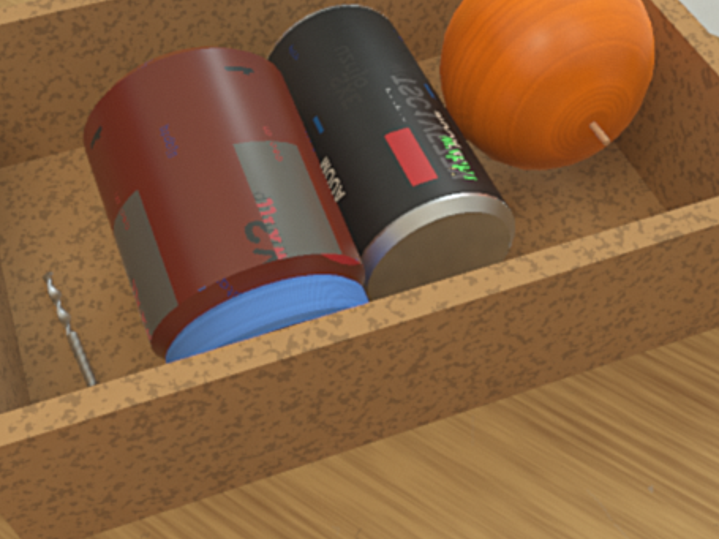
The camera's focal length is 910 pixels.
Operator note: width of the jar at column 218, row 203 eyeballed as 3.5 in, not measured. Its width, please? around 2.9 in
